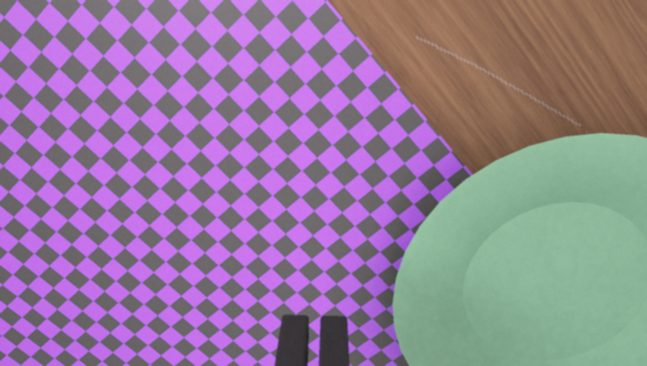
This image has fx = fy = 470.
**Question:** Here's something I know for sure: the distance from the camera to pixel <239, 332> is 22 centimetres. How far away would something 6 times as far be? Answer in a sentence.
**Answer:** It works out to 132 centimetres.

